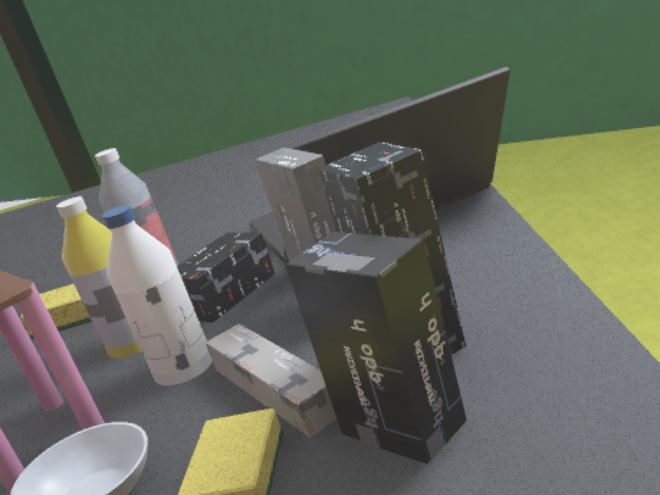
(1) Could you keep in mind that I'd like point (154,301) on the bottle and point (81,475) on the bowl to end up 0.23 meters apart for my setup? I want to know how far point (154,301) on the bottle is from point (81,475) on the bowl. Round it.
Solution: 0.19 meters
